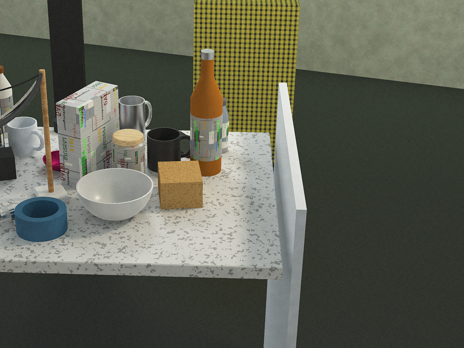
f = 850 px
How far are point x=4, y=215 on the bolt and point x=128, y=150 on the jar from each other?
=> ~1 foot
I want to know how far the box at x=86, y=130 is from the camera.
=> The camera is 6.3 feet from the box at x=86, y=130.
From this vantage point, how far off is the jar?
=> Maybe 6.4 feet.
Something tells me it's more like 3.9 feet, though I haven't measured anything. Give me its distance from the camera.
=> 6.4 feet from the camera.
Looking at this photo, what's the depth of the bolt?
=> Maybe 5.9 feet.
